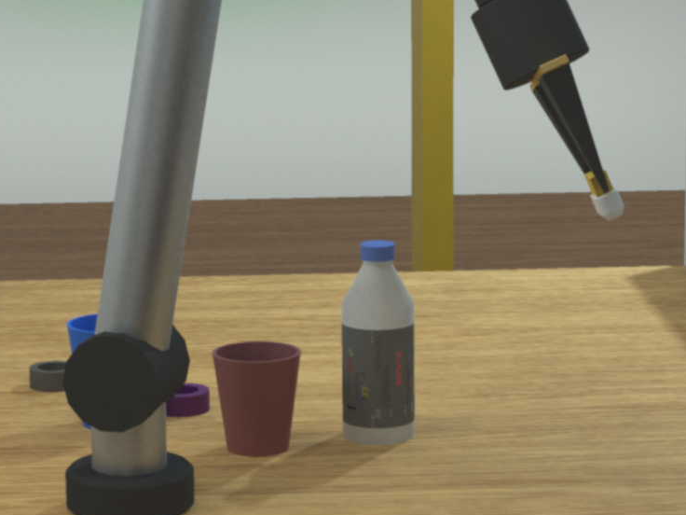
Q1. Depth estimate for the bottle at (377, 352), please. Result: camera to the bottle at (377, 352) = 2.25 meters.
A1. 2.25 meters

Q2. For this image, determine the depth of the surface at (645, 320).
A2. ~2.72 meters

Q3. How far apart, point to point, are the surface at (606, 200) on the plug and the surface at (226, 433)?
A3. ~0.47 meters

